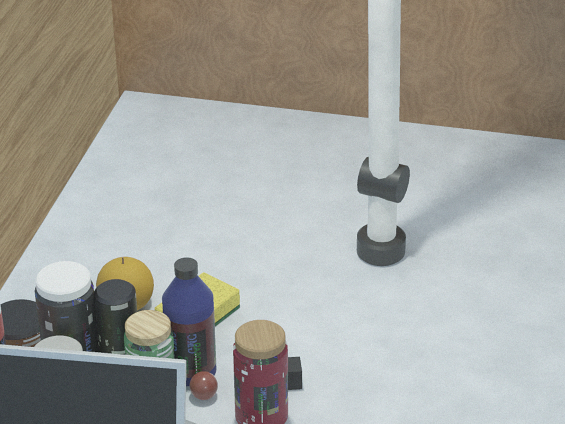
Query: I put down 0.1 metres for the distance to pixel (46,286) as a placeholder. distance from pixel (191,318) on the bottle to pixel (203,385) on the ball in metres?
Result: about 0.09 metres
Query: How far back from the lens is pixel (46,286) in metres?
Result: about 1.88 metres
